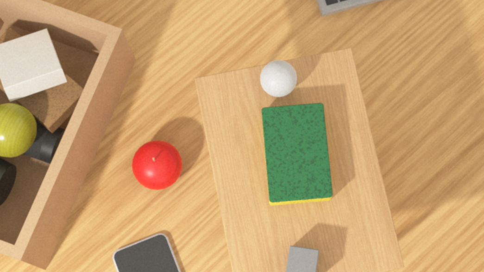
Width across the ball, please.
Approximately 1.6 inches
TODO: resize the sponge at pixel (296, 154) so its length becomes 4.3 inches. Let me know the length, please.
Approximately 4.4 inches
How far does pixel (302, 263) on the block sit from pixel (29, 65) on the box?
Approximately 16.5 inches
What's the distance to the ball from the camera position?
Approximately 40.8 inches
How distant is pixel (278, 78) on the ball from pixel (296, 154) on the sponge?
Approximately 3.5 inches
